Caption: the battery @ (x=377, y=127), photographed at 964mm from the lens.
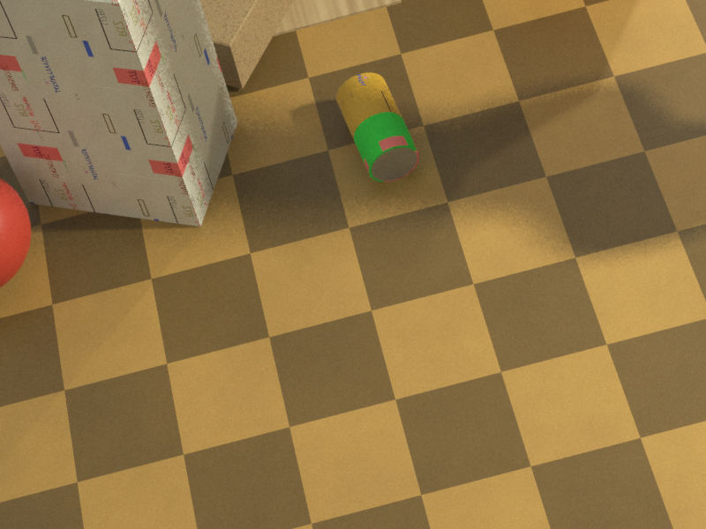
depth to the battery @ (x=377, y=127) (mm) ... 964
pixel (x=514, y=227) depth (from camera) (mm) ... 951
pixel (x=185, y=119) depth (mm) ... 932
